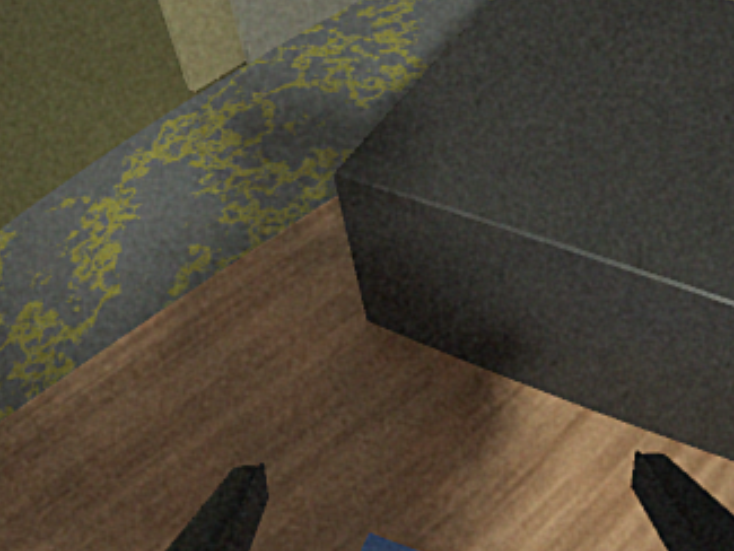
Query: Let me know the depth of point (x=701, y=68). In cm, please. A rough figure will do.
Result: 19
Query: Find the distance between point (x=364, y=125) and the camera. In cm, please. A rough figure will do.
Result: 31
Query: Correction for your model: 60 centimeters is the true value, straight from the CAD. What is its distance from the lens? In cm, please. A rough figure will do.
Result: 60
